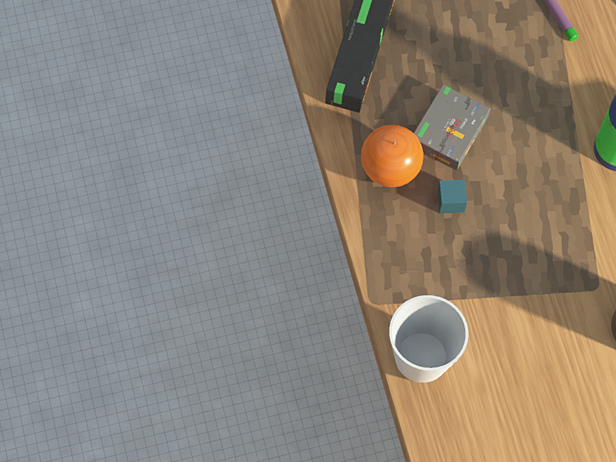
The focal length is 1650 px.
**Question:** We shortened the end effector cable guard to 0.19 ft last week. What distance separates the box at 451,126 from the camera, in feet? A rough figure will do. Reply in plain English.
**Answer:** It's about 7 ft away.

